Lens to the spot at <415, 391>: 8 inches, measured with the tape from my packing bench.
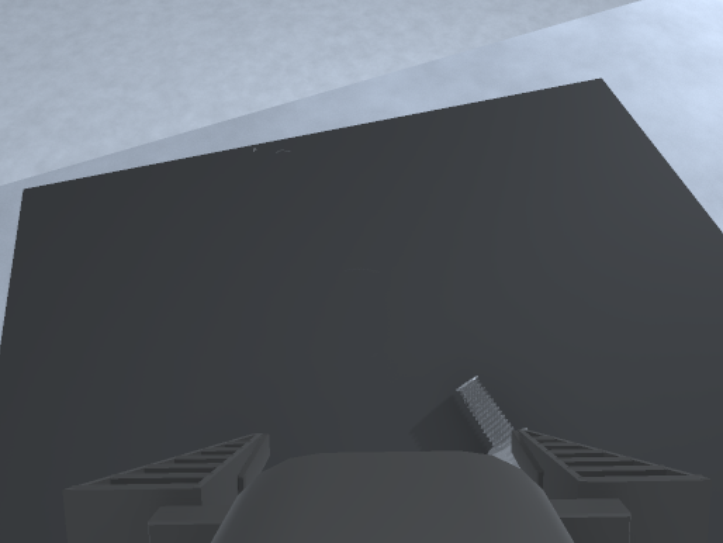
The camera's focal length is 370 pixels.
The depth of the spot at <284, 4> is 74.9 inches.
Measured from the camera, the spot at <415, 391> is 8 inches away.
